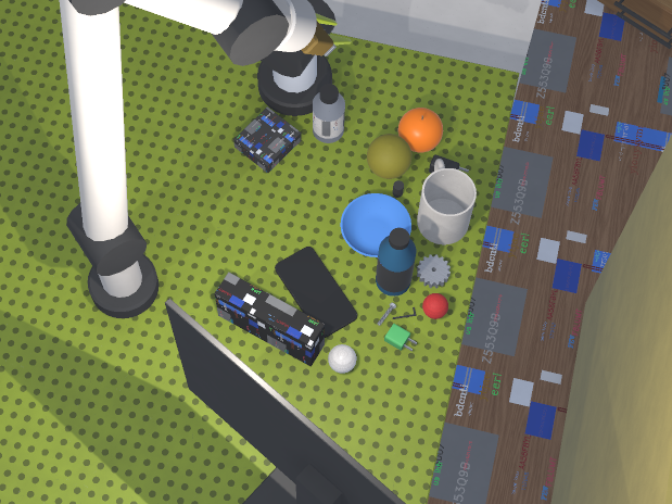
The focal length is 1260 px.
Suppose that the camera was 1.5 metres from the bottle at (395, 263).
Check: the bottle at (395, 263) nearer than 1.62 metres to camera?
Yes

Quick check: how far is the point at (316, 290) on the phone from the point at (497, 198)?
0.94 metres

